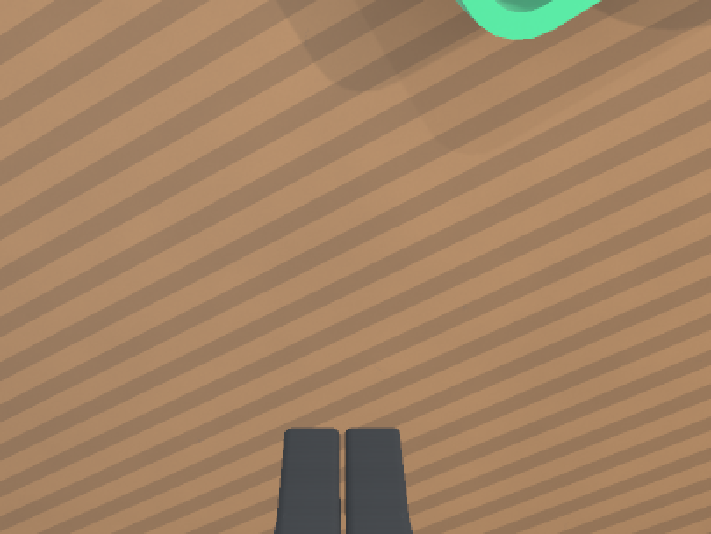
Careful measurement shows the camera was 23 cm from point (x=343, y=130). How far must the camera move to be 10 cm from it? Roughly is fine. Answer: 13 cm
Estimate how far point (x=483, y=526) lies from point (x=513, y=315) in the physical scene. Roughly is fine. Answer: 9 cm
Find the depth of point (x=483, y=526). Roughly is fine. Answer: 30 cm
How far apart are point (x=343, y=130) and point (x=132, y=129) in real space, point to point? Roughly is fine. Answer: 6 cm
